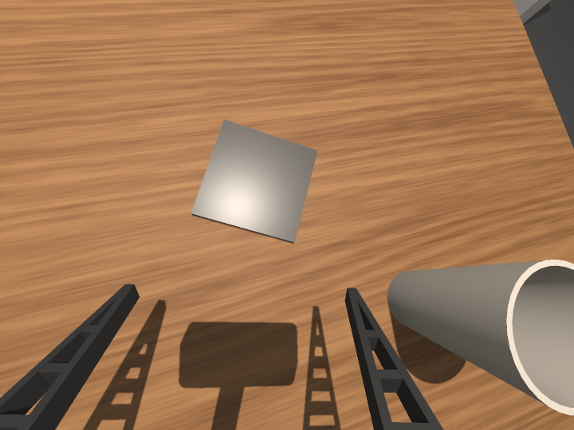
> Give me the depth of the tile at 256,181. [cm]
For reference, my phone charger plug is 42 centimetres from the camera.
The camera is 21 centimetres from the tile at 256,181.
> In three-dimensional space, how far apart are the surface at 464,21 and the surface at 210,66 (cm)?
roughly 30.5 centimetres
